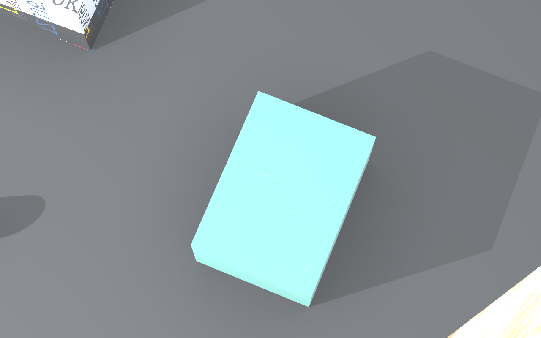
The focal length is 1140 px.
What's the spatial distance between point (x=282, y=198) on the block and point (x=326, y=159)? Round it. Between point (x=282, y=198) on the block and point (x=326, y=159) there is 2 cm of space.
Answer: 2 cm
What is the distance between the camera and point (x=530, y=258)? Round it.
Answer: 40 cm
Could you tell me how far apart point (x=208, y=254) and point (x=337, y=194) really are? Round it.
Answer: 5 cm
